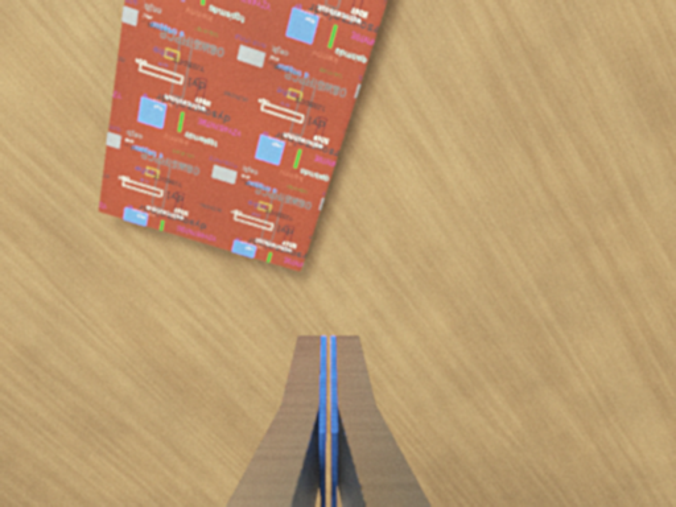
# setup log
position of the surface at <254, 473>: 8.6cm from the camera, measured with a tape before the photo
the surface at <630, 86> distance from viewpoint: 30.2cm.
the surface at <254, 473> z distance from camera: 8.6cm.
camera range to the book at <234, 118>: 30.4cm.
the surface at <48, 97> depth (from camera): 31.8cm.
